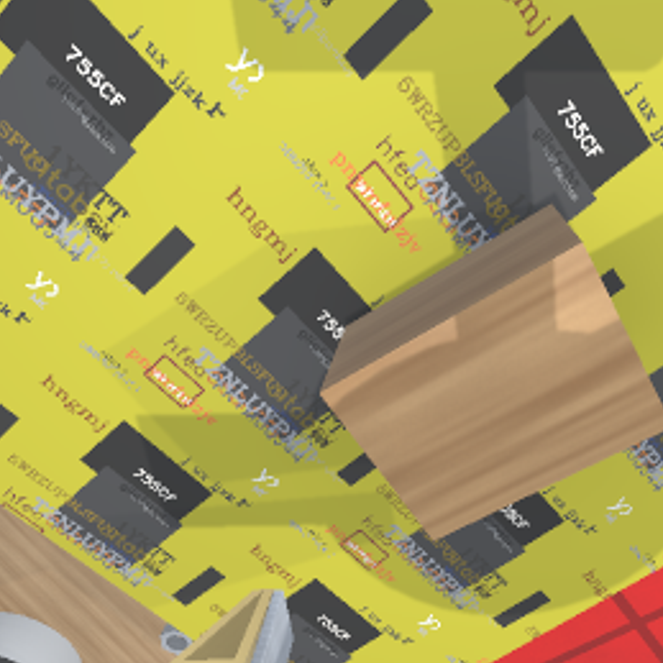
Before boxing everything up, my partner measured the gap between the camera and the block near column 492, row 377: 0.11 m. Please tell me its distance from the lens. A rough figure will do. Based on your figure, 0.11 m.
